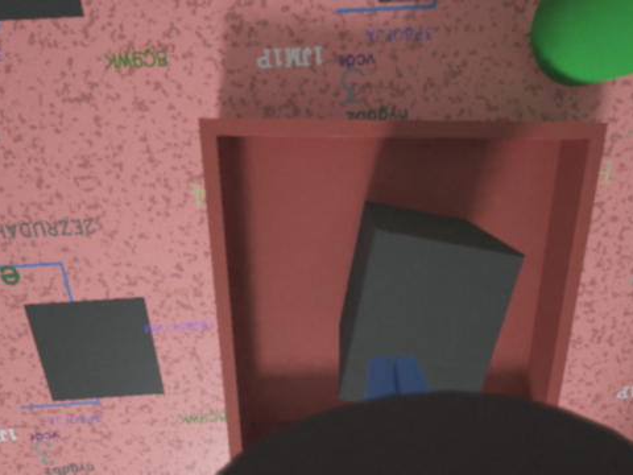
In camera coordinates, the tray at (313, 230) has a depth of 19.6 centimetres.
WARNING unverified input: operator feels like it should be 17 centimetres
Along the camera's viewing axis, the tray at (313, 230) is 19.6 centimetres out.
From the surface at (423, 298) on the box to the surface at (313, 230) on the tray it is 8 centimetres.
